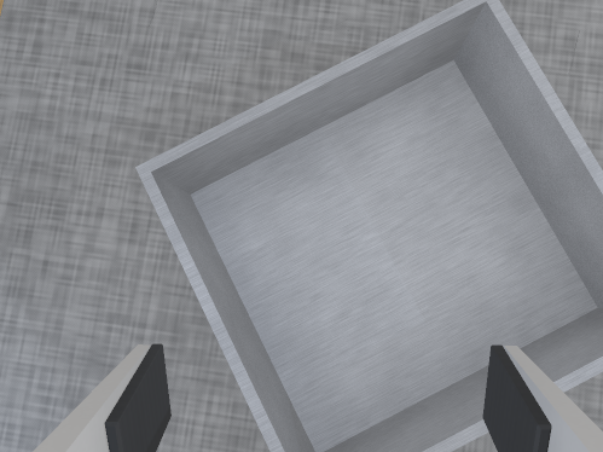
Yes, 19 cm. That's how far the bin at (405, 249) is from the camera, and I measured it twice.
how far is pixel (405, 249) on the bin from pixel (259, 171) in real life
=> About 6.5 cm
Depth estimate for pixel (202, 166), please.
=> About 17.3 cm
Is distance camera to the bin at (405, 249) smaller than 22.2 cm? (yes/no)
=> Yes
